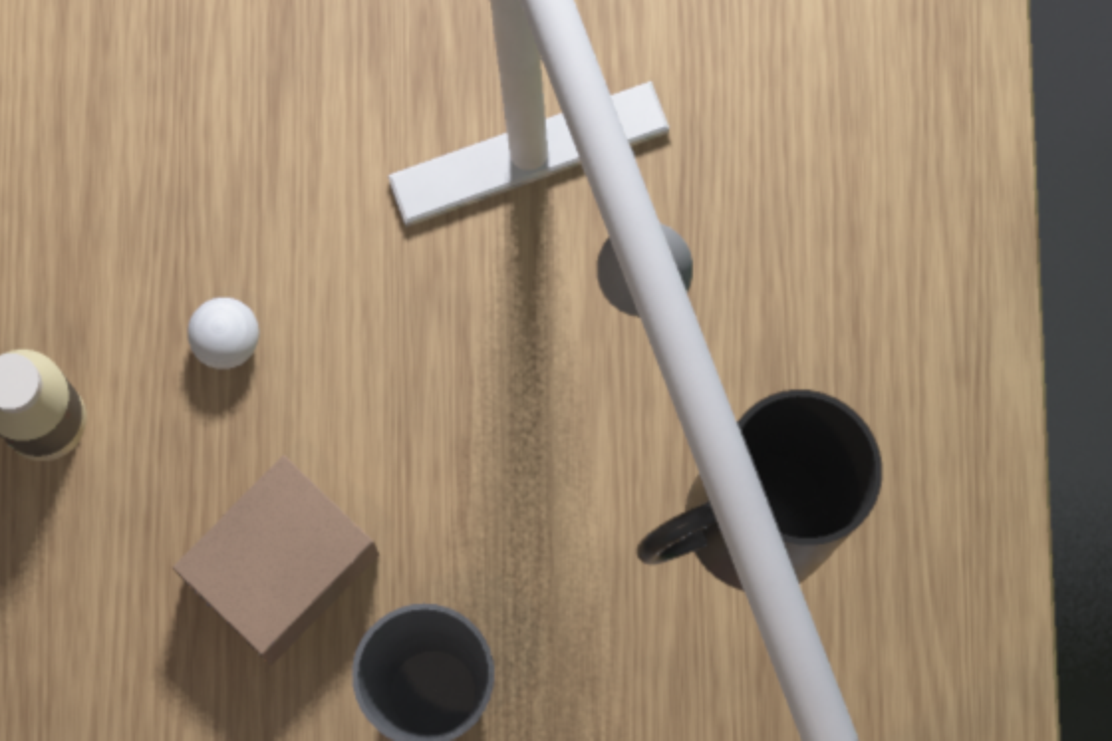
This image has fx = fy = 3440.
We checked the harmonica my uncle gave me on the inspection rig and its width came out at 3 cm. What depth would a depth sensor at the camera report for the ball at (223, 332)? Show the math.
True span ≈ 3.8 cm
Opposite edges: (199, 358), (248, 308)
Apparent span = √((248 − 199)² + (358 − 308)²) = 70 px
Depth = focal length × true span / apparent span = 3440 × 3.8 / 70 = 186.7 cm
